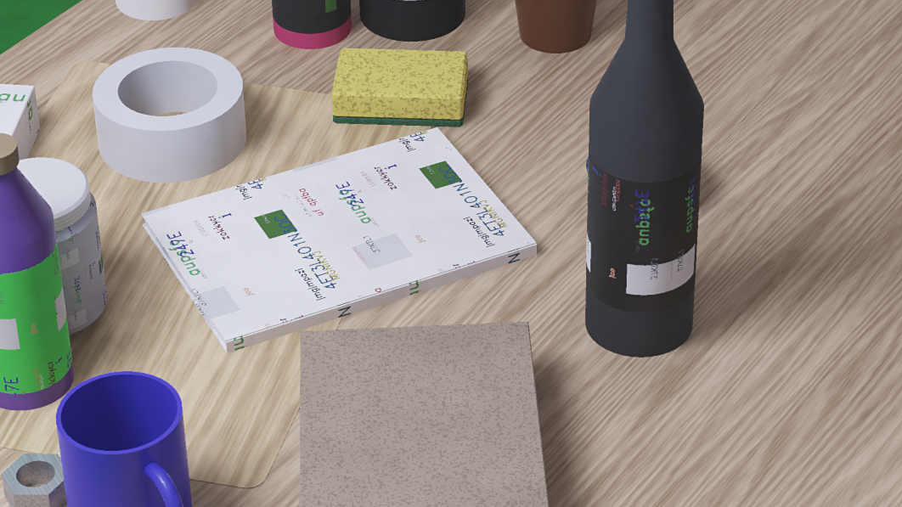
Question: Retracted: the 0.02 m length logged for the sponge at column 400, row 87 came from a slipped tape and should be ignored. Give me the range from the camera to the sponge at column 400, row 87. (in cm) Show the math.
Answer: Physical size ≈ 10.4 cm
Opposite edges: (333, 85), (466, 89)
Apparent size = √((466 − 333)² + (89 − 85)²) = 133 px
Focal length ≈ 2560 px
Distance from the camera = focal length × physical size ÷ apparent size = 2560 × 10.4 ÷ 133 = 200.2 cm
